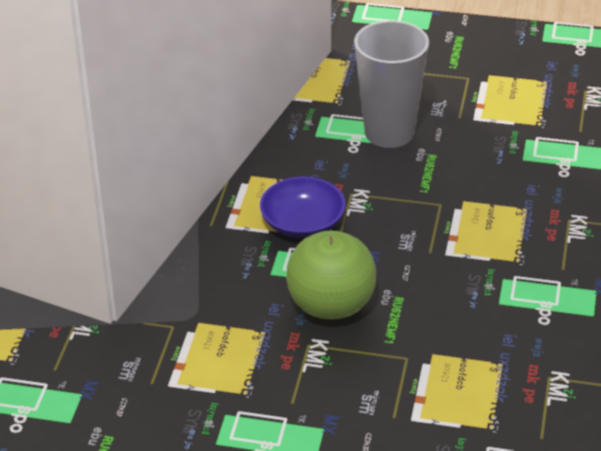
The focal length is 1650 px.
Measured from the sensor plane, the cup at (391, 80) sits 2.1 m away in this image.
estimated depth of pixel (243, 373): 1.9 m
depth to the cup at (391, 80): 2.1 m
